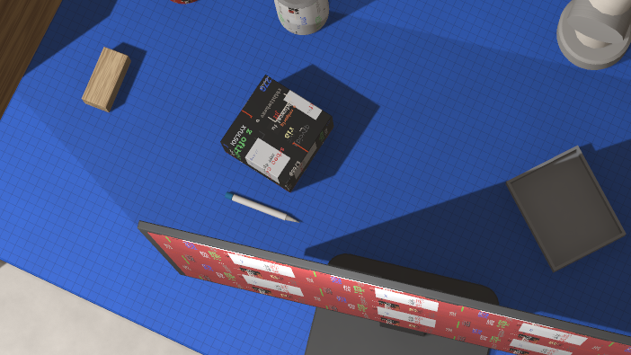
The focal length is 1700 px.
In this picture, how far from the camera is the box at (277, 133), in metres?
approximately 2.08 m
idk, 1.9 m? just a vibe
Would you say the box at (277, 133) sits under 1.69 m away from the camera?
nope
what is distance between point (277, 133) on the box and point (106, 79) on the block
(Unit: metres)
approximately 0.23 m
